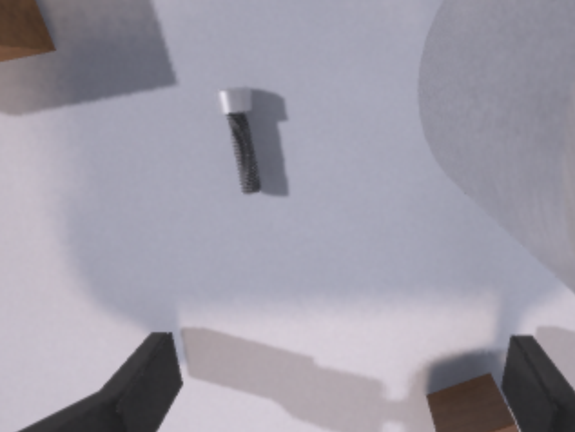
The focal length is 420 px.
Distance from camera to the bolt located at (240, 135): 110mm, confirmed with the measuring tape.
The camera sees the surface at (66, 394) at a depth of 150mm.
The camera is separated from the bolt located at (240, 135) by 110mm.
